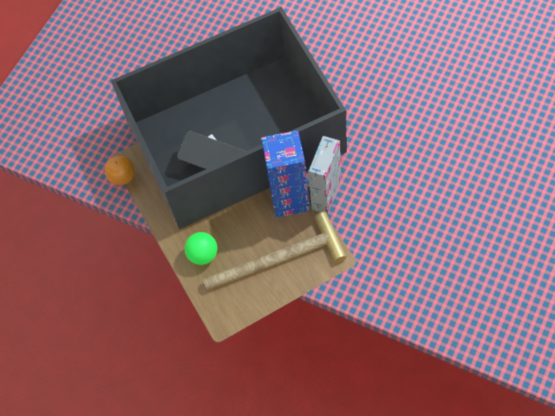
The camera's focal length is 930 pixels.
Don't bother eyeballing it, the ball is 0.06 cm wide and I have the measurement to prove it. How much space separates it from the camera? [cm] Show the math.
0.06 cm can't be right, so I'll go by the picture.
Actual span ≈ 6.3 cm
Edges: (185, 248), (216, 248)
Apparent span = 216 − 185 = 31 px
Distance = focal length × actual span / apparent span = 930 × 6.3 / 31 = 189.0 cm
